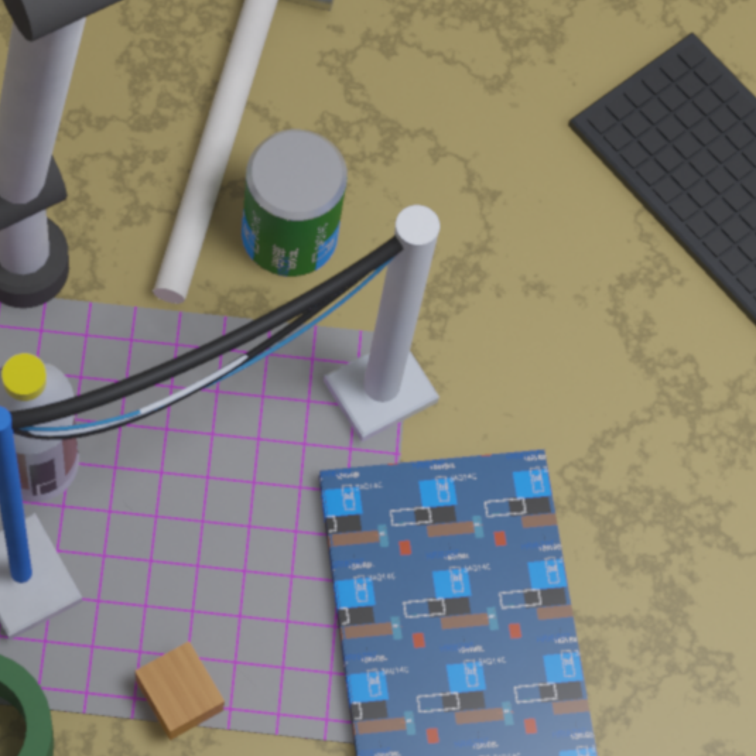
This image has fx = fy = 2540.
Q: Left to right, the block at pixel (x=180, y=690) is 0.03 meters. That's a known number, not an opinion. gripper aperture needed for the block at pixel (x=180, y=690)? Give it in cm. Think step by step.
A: Real span ~ 3.0 cm (from the question)
So the width is 3.0 cm.
